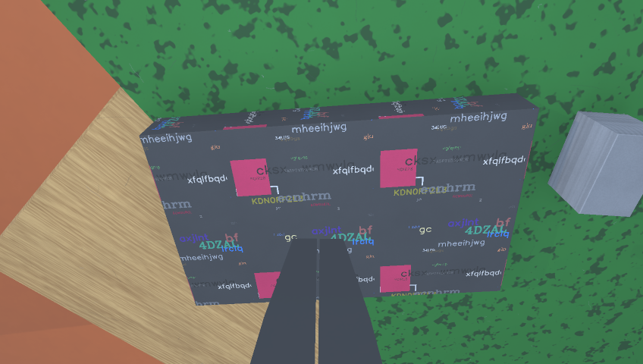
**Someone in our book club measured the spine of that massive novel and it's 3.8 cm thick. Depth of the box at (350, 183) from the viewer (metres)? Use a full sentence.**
The box at (350, 183) is at a depth of 0.233 m.

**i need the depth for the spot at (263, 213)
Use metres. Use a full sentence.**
The depth at the spot at (263, 213) is 0.244 m.

